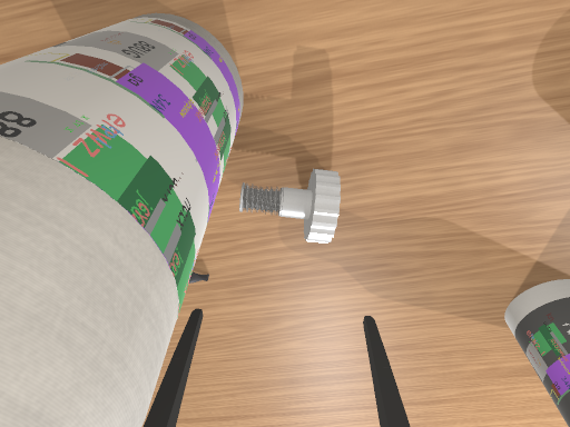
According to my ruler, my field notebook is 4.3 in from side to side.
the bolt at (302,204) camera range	7 in.
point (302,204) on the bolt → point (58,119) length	5 in.
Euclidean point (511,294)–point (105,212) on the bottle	11 in.
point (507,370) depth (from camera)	12 in.
